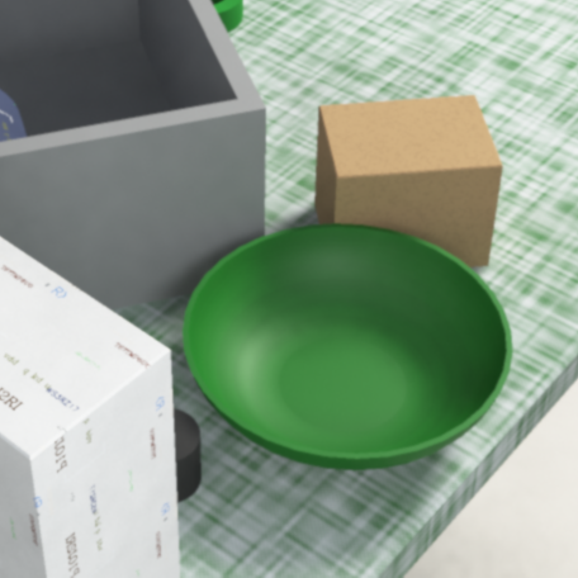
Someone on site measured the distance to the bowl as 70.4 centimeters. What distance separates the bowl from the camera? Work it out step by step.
Depth = 70.4 cm (your figure)
No estimate is needed, so the answer is 70.4 cm.
